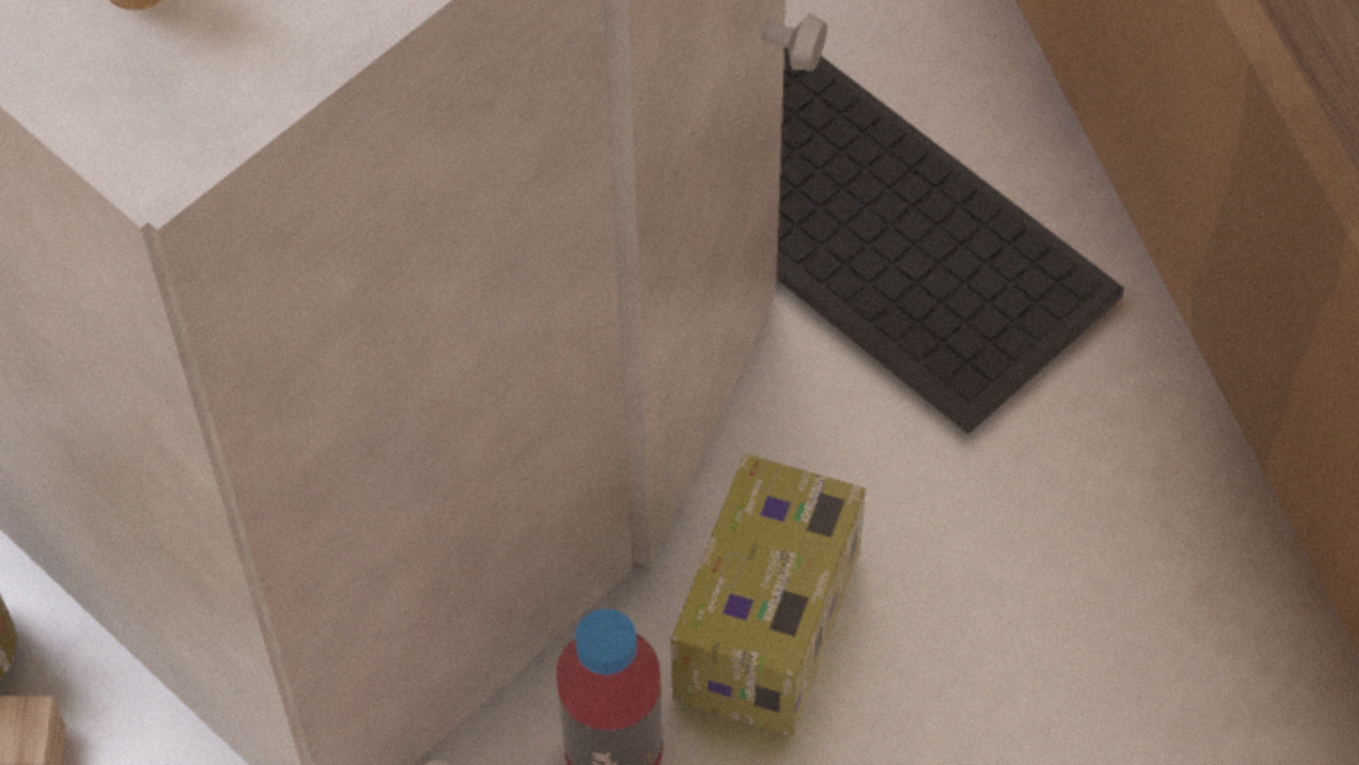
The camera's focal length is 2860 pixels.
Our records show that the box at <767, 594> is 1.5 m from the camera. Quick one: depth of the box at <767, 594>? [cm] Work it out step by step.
Depth = 150.0 cm (your figure)
So the depth is 150.0 cm.
